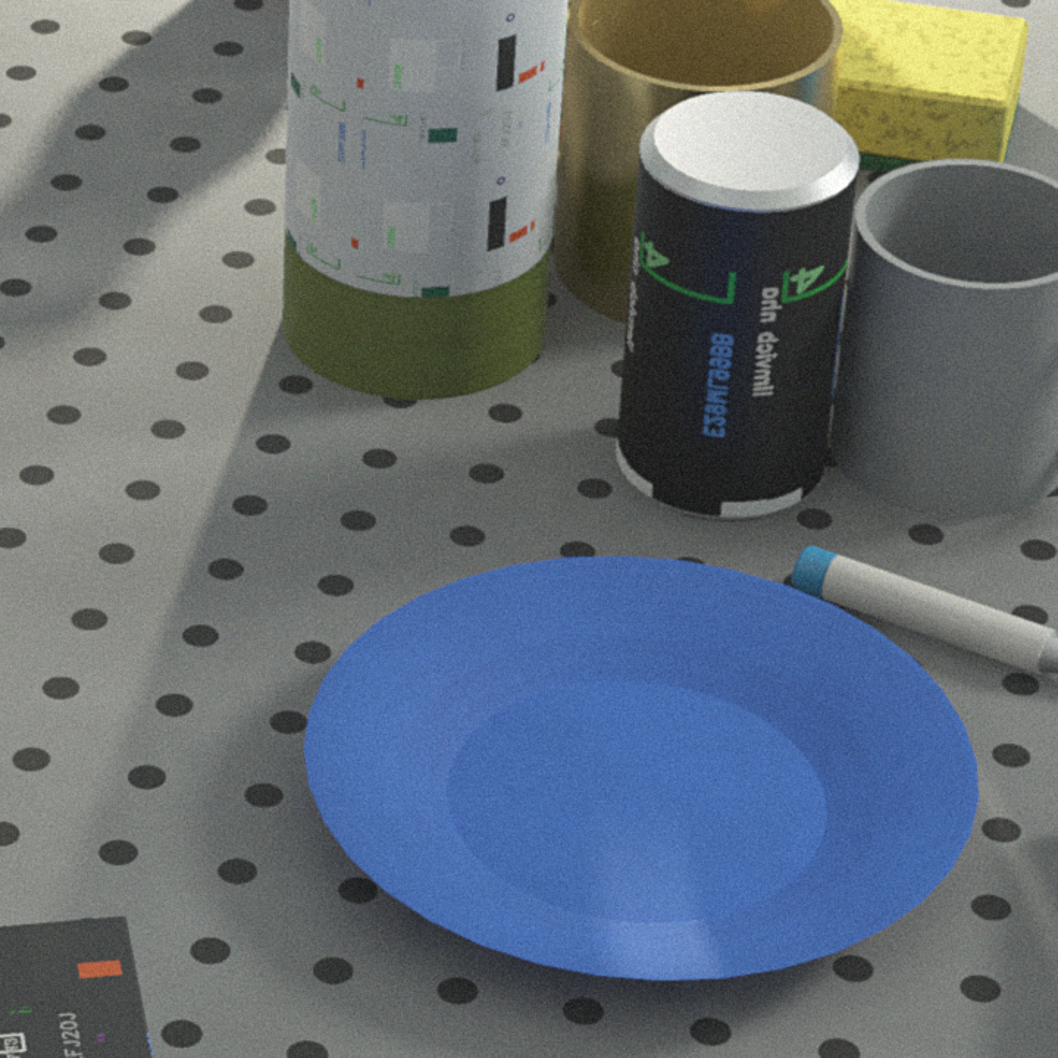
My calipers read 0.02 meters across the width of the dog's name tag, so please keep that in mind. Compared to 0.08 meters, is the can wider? No.
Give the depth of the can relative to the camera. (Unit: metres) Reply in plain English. Roughly 1.34 meters from the viewpoint.
